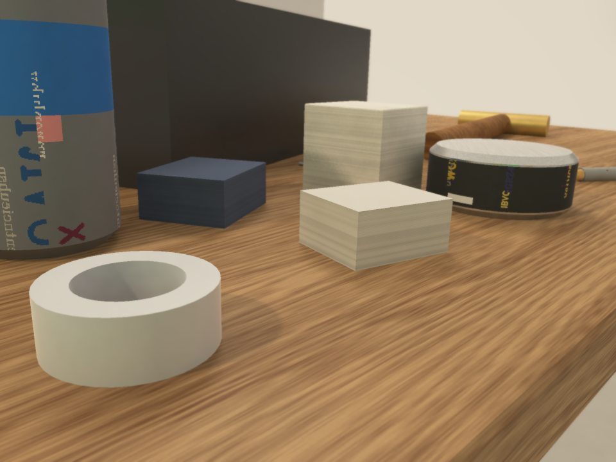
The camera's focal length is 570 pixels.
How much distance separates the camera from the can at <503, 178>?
12 inches.

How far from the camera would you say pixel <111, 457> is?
5 inches.

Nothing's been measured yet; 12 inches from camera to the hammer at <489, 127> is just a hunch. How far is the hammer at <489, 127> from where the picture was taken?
25 inches.

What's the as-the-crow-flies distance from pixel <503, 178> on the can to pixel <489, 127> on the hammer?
14 inches.

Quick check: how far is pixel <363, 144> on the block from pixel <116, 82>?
6 inches.

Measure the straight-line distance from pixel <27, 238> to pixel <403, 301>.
6 inches.

